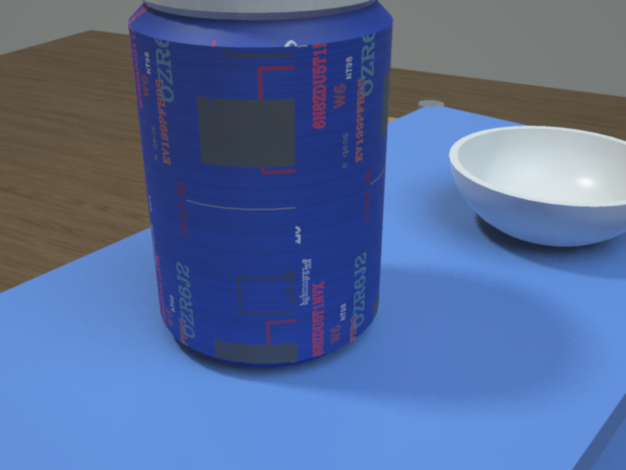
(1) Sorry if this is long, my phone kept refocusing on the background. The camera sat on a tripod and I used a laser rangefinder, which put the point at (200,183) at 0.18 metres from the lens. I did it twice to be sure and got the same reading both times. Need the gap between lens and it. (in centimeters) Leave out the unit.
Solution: 18
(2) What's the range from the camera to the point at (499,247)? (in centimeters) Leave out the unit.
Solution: 27.3
